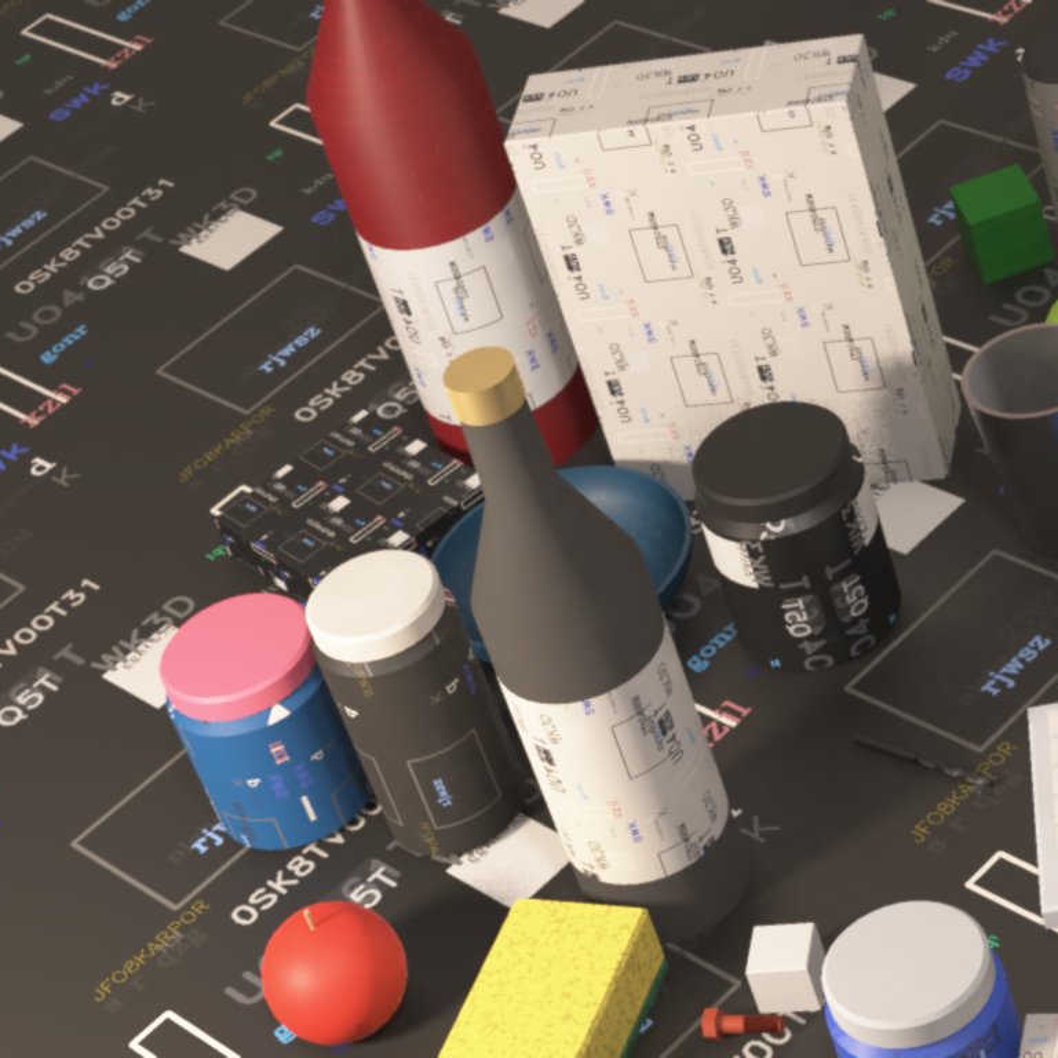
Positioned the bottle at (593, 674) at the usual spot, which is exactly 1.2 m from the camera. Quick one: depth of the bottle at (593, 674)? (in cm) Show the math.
Depth = 120.0 cm (your figure)
So the depth is 120.0 cm.
